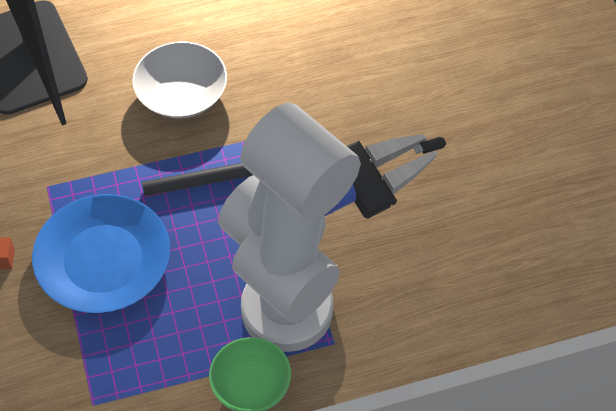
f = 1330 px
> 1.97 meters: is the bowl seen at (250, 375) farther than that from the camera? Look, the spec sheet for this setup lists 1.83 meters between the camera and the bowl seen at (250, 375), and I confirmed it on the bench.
Nope
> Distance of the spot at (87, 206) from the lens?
Around 1.96 meters
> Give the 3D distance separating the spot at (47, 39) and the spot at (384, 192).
Around 0.66 meters
